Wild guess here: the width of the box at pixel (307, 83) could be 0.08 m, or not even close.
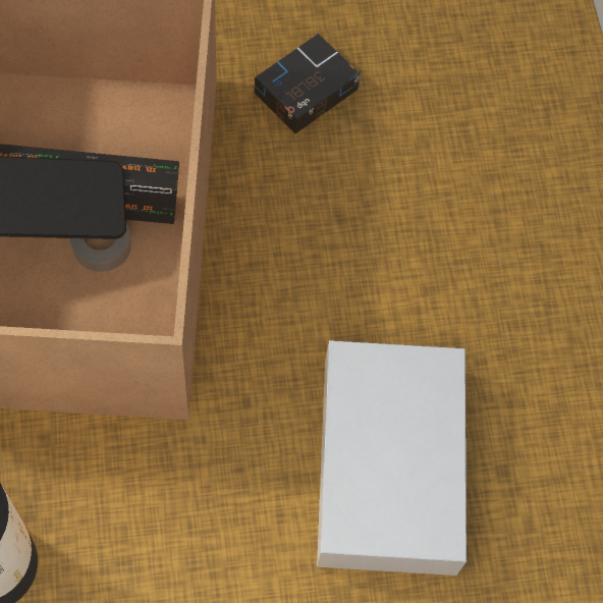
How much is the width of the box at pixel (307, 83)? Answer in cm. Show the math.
Depth ≈ 126.4 cm
Endpoints: (271, 108), (342, 57)
Apparent size = sqrt((342 - 271)^2 + (108 - 57)^2) = 87 px
Focal length ≈ 1230 px
True size = depth * apparent size / focal length = 126.4 * 87 / 1230 = 8.9 cm
